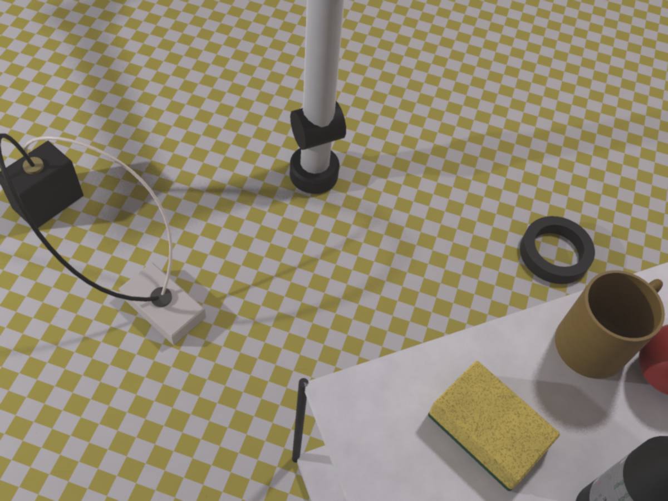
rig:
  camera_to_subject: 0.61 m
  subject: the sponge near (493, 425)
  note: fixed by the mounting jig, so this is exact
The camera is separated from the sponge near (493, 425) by 0.61 m.
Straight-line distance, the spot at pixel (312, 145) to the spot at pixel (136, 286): 0.28 m.
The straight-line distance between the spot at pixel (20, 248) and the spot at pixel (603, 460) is 0.72 m.
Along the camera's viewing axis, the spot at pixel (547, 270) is 0.96 m out.
